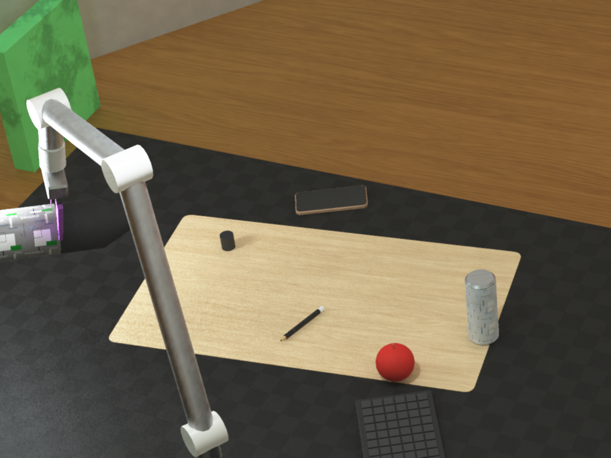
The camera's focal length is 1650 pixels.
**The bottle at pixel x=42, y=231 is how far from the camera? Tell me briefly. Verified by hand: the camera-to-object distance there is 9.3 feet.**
The depth is 9.3 feet.

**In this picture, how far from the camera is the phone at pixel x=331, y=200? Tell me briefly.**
The camera is 10.7 feet from the phone at pixel x=331, y=200.

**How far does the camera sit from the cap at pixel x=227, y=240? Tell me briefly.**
The camera is 10.4 feet from the cap at pixel x=227, y=240.

